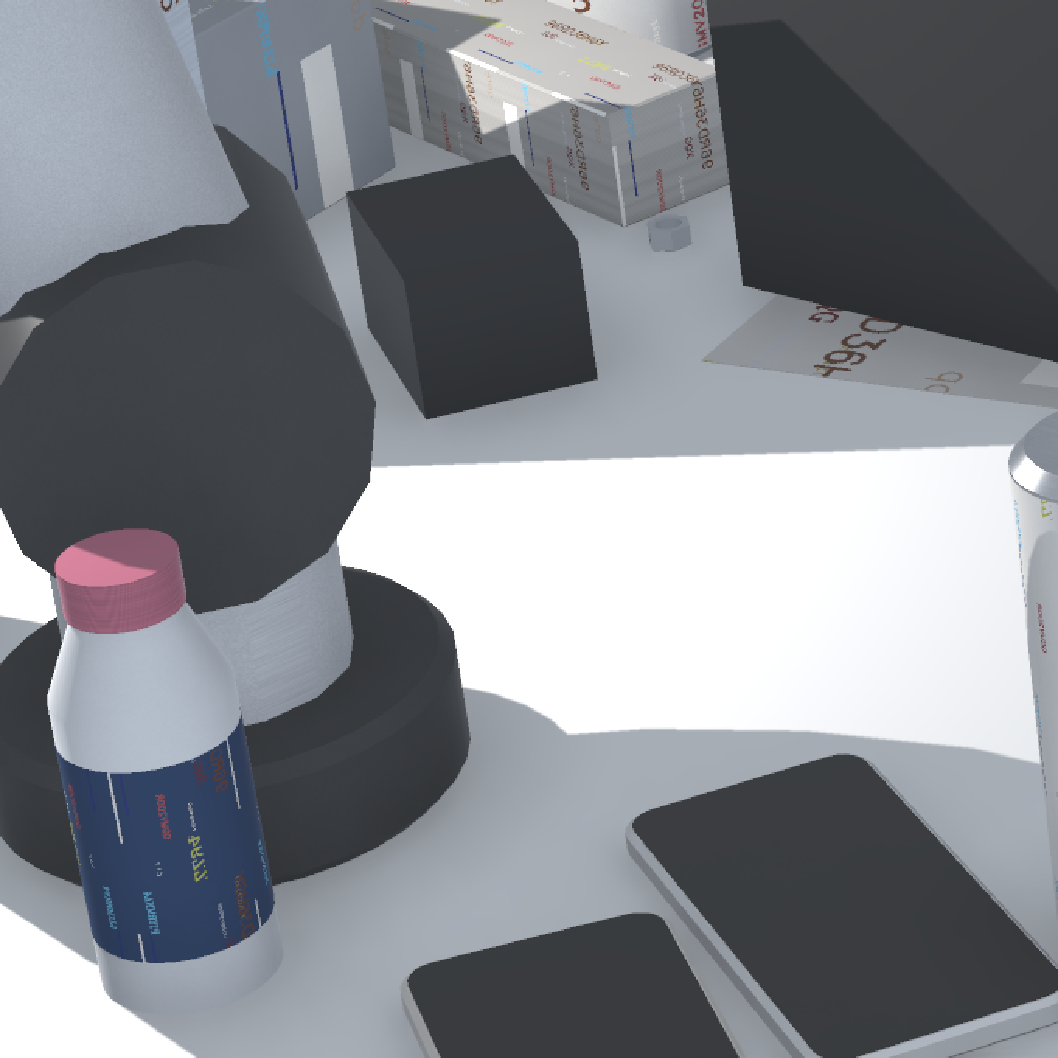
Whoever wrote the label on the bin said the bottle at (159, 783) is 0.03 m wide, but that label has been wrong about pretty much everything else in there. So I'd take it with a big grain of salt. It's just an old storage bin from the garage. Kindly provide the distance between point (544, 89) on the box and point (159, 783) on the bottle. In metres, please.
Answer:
about 0.49 m
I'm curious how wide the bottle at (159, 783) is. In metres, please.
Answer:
about 0.05 m
